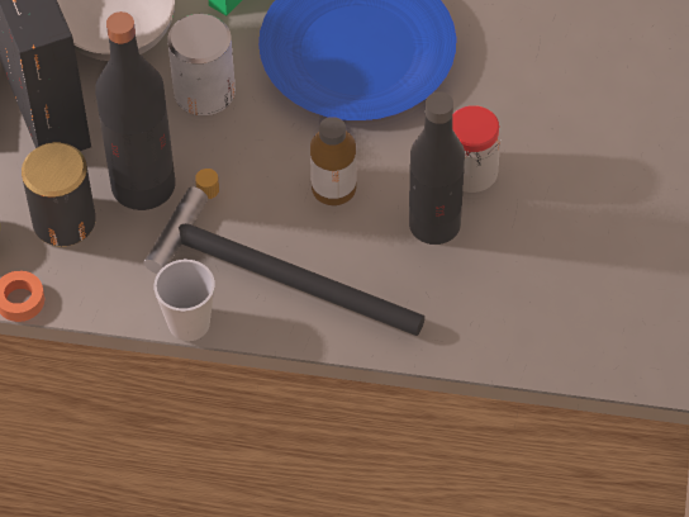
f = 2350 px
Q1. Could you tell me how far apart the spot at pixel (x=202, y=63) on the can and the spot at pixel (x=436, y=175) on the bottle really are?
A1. 1.1 feet

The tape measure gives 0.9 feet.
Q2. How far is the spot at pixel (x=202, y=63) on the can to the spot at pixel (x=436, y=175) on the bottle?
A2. 0.9 feet

